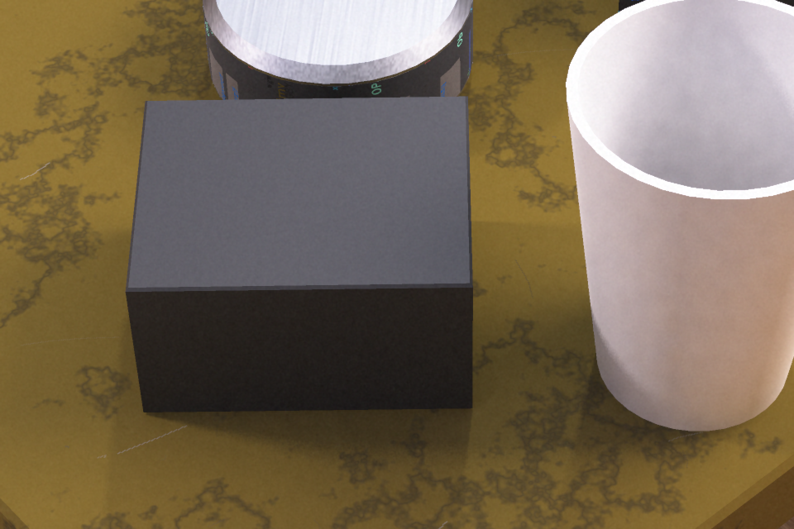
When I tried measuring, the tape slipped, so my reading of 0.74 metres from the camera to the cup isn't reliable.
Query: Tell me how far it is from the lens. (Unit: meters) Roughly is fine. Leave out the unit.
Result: 0.63
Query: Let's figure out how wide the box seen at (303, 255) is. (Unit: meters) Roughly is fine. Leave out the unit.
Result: 0.09
